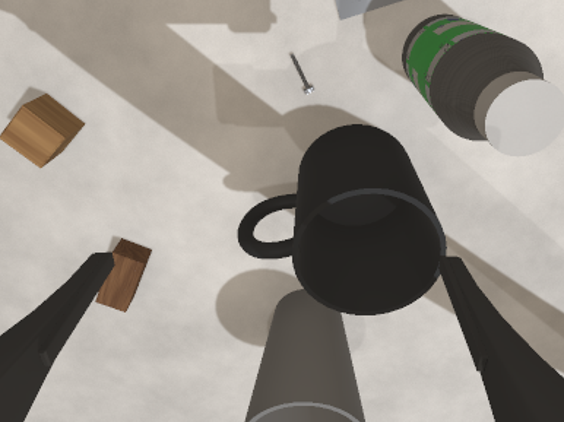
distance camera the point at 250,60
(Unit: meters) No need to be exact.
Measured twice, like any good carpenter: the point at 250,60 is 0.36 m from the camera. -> 0.36 m
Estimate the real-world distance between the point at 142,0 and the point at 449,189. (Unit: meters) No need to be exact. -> 0.3 m
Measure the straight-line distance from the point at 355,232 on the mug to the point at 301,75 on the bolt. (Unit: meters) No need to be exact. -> 0.15 m
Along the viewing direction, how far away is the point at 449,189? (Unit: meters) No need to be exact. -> 0.4 m
